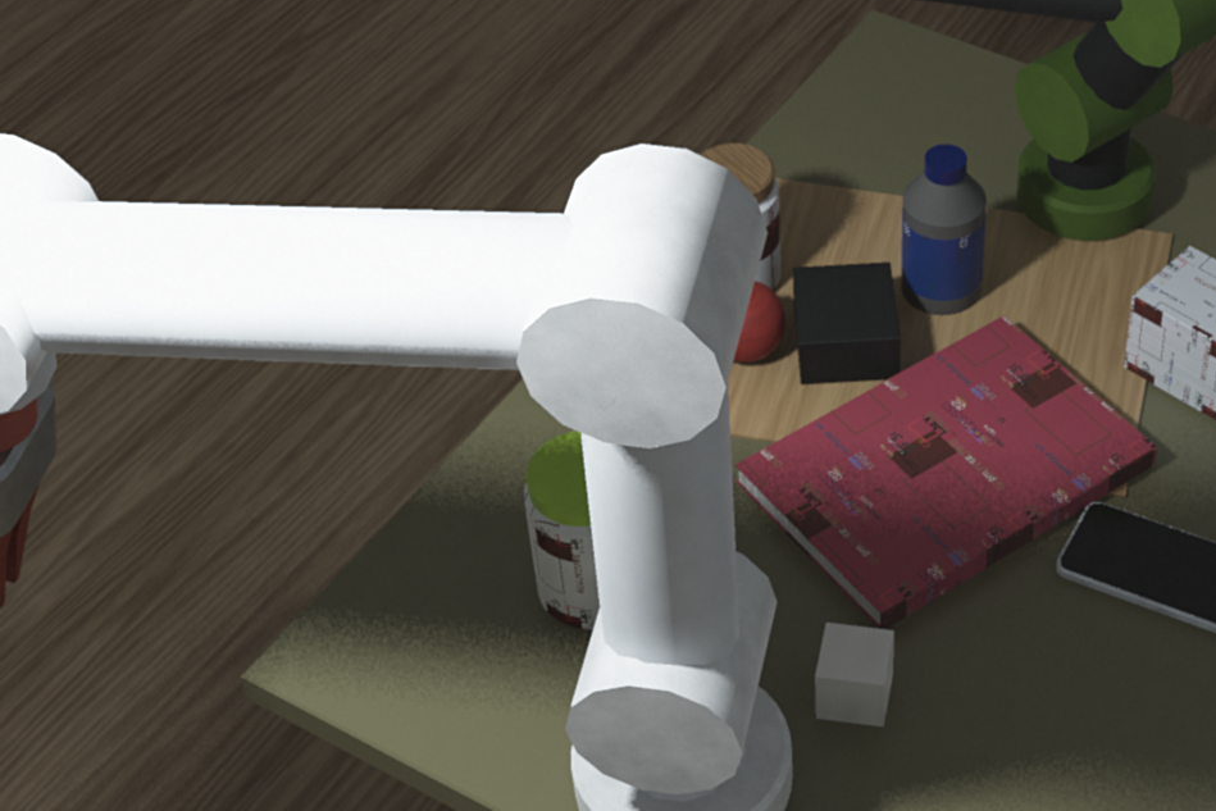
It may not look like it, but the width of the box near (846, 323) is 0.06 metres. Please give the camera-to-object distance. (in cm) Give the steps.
True size ≈ 6.0 cm (from the question)
Edges: (796, 326), (897, 320)
Size in the image = √((897 − 796)² + (326 − 320)²) = 101 px
Focal length ≈ 2410 px
Depth = focal length × true size / size in the image = 2410 × 6.0 / 101 = 143.2 cm
